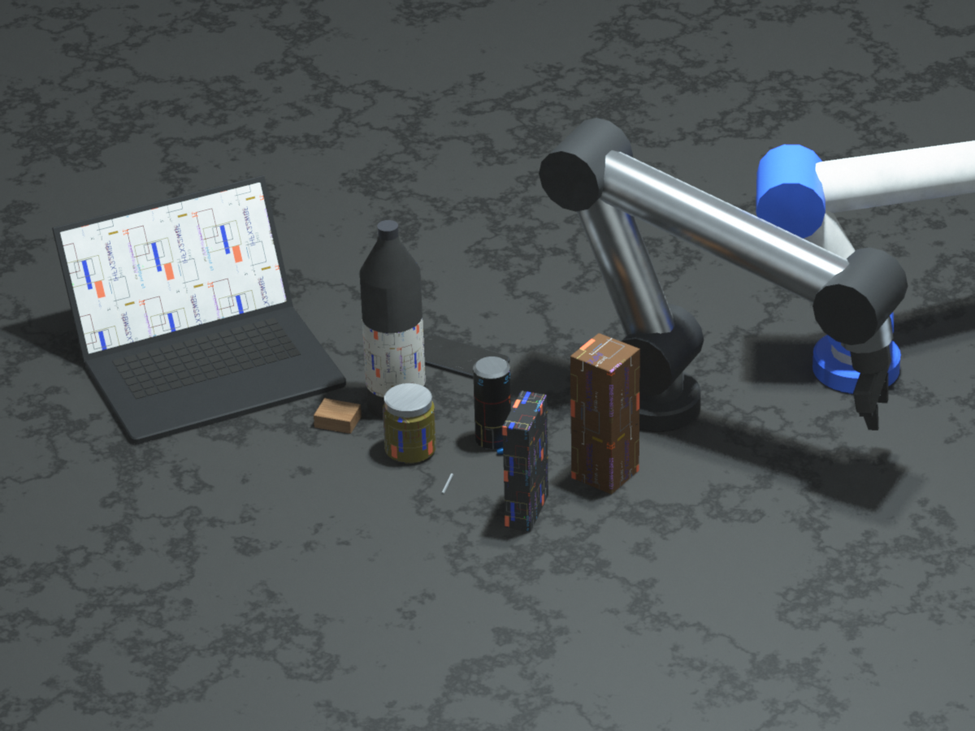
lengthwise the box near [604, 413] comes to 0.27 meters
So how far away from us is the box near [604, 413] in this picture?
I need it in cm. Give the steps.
Real size = 27.0 cm (given)
Opposite edges: (604, 335), (604, 490)
Apparent size = 490 - 335 = 155 px
Focal length ≈ 3040 px
Depth = focal length × real size / apparent size = 3040 × 27.0 / 155 = 529.5 cm
